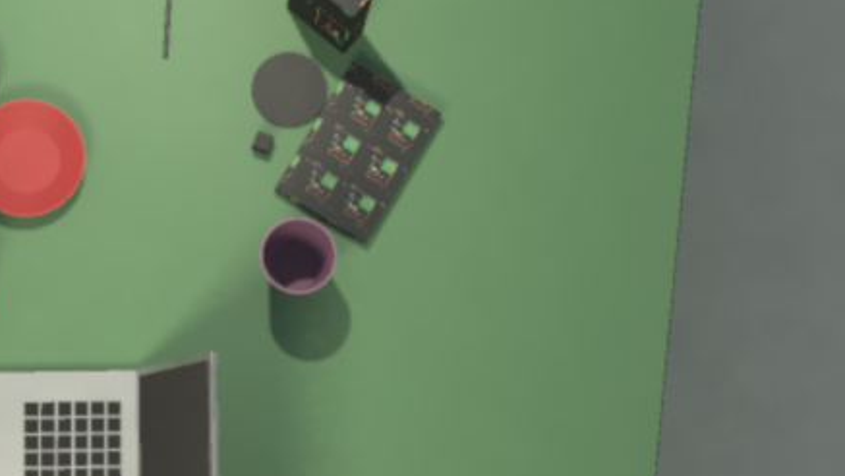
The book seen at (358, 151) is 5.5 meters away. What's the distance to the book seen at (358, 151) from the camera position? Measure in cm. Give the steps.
Distance ≈ 550.0 cm (from the question)
There's nothing to calculate: the depth is 550.0 cm.
